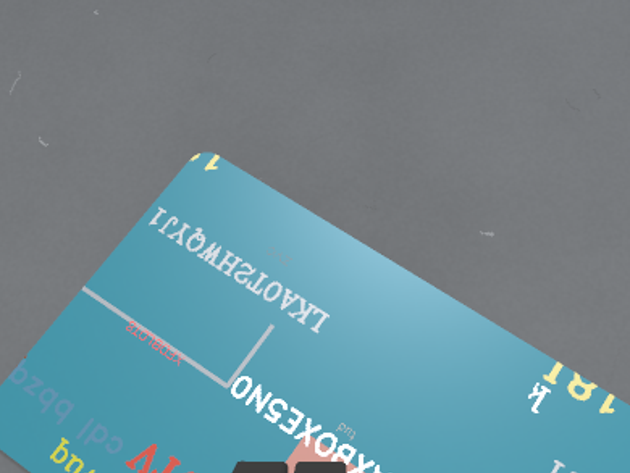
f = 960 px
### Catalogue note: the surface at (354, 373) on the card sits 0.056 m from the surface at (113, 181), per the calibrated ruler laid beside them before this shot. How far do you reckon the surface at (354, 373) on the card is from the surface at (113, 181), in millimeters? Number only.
56

